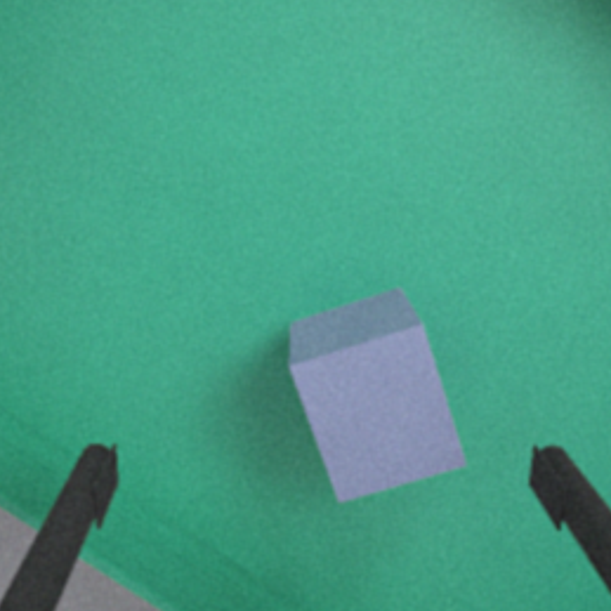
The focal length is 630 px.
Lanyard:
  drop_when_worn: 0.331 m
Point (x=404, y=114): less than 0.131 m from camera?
No.
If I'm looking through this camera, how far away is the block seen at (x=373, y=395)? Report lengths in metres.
0.143 m.
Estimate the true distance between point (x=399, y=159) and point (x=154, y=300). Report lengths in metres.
0.074 m.
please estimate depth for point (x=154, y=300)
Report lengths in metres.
0.168 m.
